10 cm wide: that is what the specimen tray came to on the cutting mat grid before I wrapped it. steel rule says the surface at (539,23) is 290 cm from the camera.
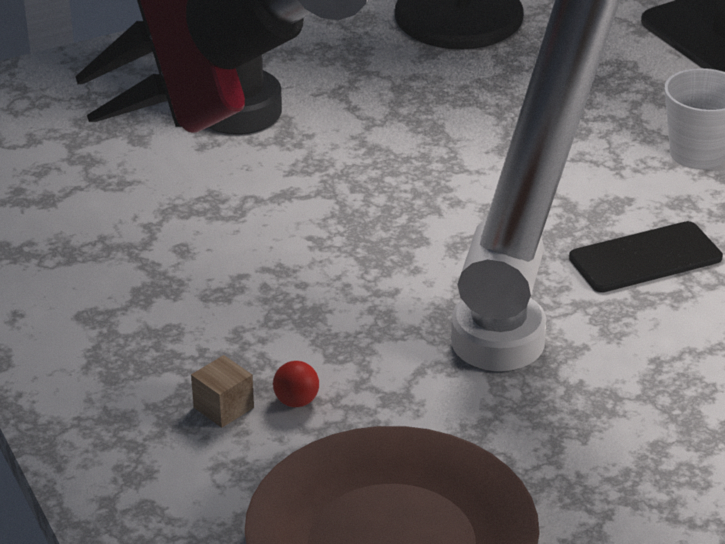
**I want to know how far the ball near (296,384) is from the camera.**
216 cm

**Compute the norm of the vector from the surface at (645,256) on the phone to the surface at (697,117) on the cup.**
23 cm

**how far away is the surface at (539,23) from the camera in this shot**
290 cm

